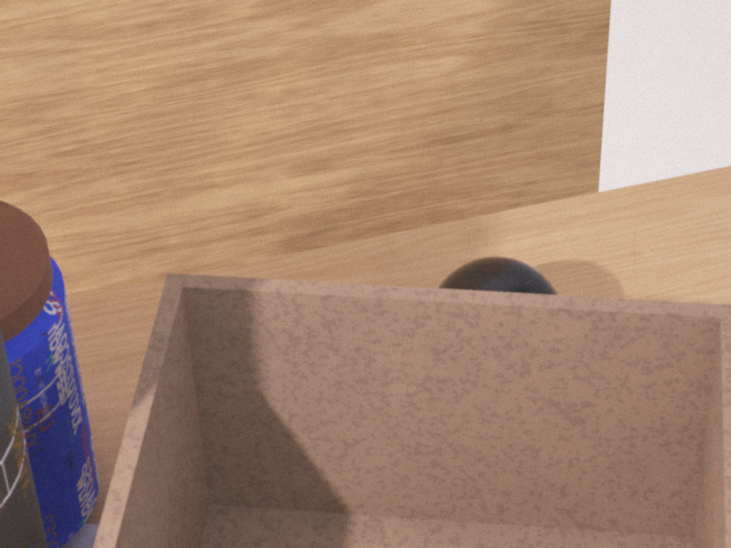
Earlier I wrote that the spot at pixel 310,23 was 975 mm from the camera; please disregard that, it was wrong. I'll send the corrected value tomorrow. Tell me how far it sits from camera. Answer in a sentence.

The camera sees the spot at pixel 310,23 at a depth of 1144 mm.

